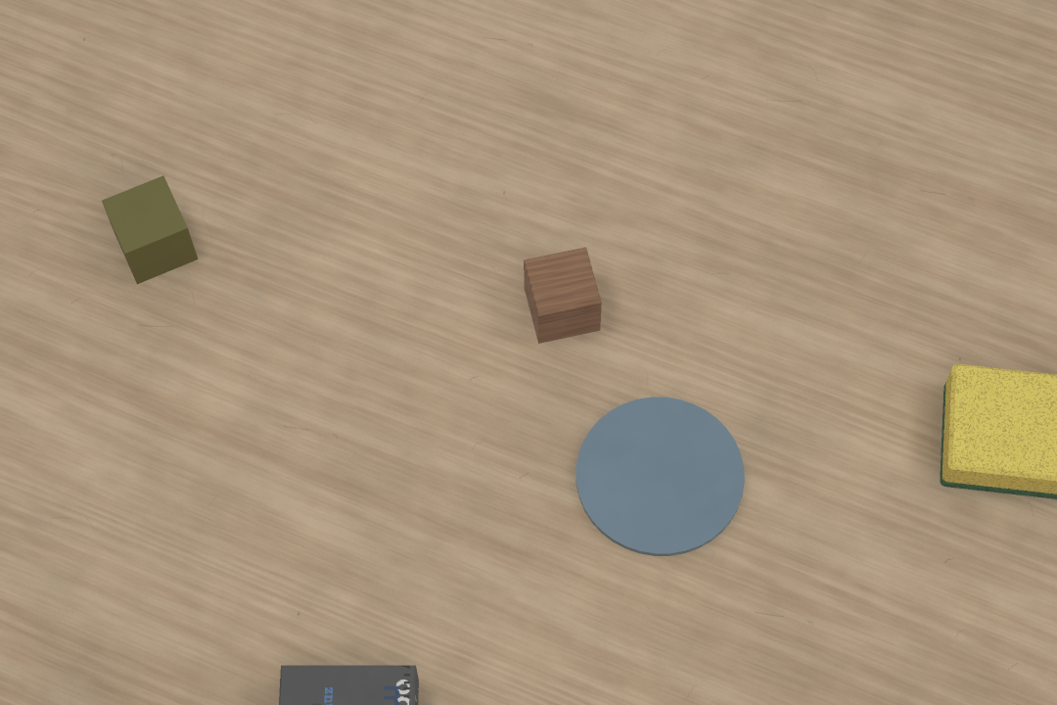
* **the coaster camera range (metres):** 1.07
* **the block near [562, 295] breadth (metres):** 0.037
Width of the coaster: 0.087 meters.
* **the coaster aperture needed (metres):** 0.087
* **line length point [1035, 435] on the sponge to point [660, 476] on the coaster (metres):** 0.193
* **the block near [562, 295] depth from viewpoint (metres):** 1.077
